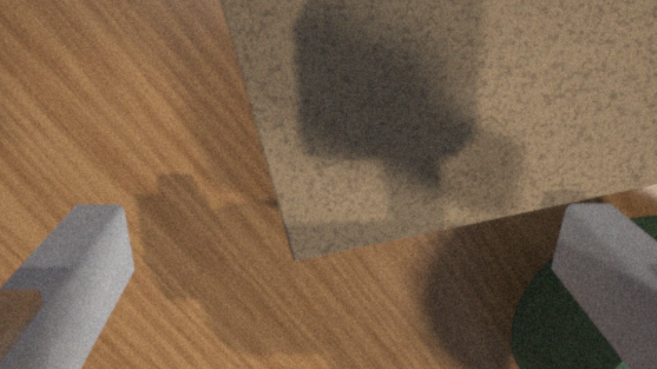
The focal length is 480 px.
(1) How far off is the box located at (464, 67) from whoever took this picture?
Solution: ~12.1 cm.
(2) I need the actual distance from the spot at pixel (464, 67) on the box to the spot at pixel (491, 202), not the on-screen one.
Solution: ~4 cm.
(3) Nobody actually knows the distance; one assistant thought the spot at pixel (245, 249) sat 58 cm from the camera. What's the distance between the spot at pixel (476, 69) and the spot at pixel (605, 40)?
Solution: ~3.2 cm.
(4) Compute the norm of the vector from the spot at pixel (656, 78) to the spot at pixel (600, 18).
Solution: ~2.3 cm.
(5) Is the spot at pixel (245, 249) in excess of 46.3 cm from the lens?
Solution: No.
